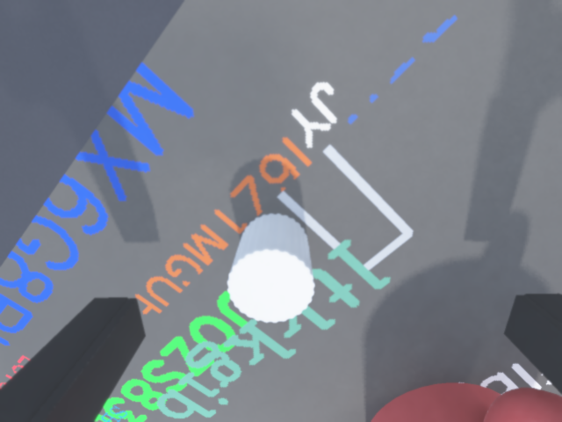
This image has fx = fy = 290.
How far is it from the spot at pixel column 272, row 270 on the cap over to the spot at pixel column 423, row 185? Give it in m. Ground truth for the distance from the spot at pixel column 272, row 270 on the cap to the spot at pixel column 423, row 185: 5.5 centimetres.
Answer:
Straight-line distance, the spot at pixel column 272, row 270 on the cap to the spot at pixel column 423, row 185: 0.055 metres.
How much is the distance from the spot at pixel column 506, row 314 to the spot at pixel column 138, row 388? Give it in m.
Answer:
Between the spot at pixel column 506, row 314 and the spot at pixel column 138, row 388, the distance is 0.153 metres.
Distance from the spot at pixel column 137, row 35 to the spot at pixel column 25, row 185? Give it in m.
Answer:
Measured in 3D, the distance from the spot at pixel column 25, row 185 to the spot at pixel column 137, row 35 is 0.061 metres.
